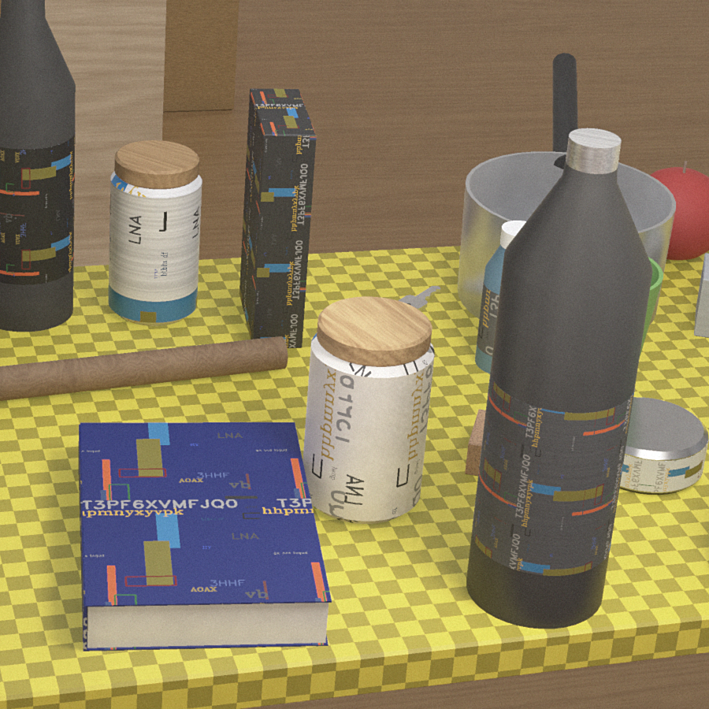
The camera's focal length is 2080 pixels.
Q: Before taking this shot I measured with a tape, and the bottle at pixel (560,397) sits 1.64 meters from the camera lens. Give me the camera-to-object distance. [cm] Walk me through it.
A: Distance = 164.0 cm (as stated)
There's nothing to calculate: the depth is 164.0 cm.
